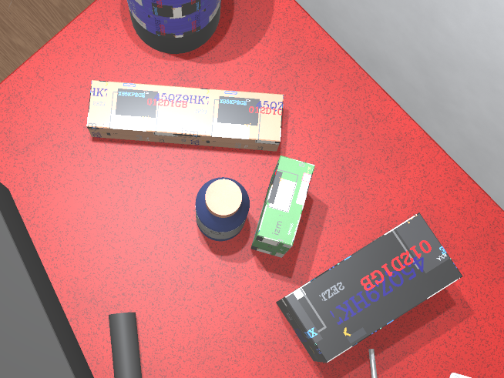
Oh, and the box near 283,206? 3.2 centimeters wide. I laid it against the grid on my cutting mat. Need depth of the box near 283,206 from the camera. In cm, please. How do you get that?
Actual size = 3.2 cm (given)
Edges: (264, 201), (301, 212)
Apparent size = √((301 − 264)² + (212 − 201)²) = 39 px
Focal length ≈ 780 px
Distance = focal length × actual size / apparent size = 780 × 3.2 / 39 = 64.0 cm
